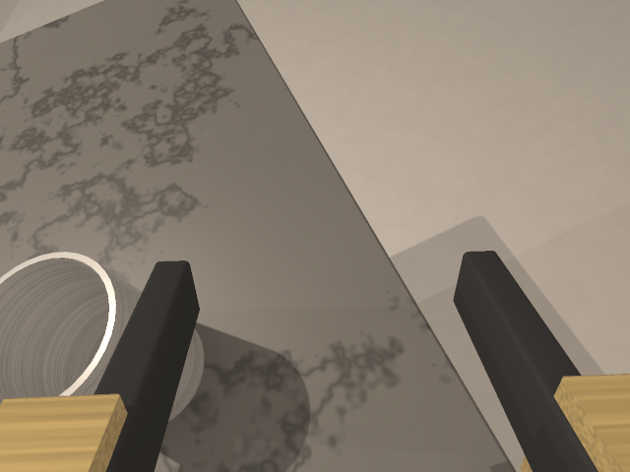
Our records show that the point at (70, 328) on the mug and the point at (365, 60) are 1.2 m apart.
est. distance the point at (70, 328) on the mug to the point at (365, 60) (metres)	1.2
